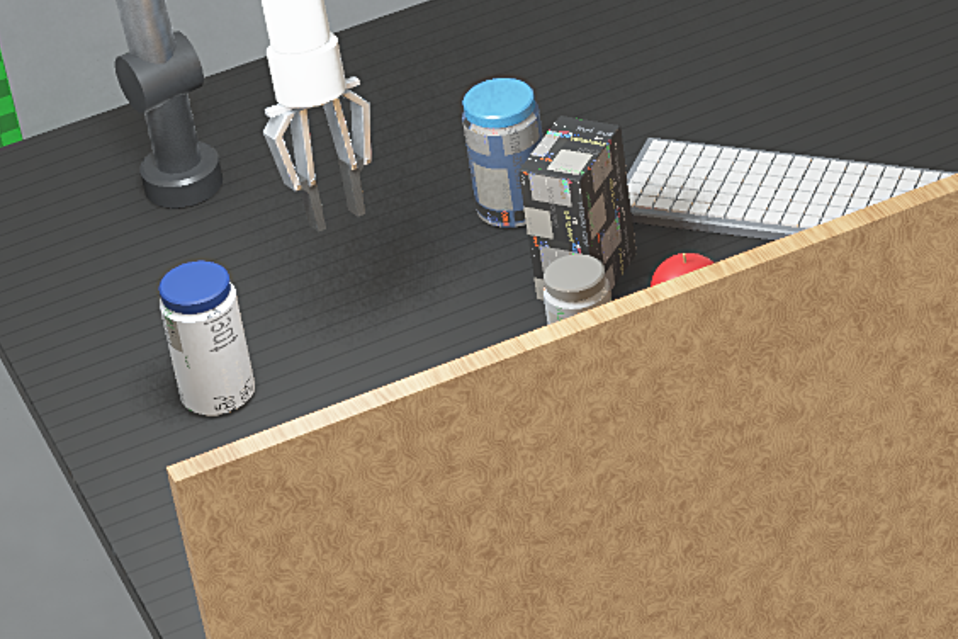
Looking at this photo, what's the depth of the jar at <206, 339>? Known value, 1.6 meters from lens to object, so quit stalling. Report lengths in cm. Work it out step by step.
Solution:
Depth = 160.0 cm (as stated)
There's nothing to calculate: the depth is 160.0 cm.
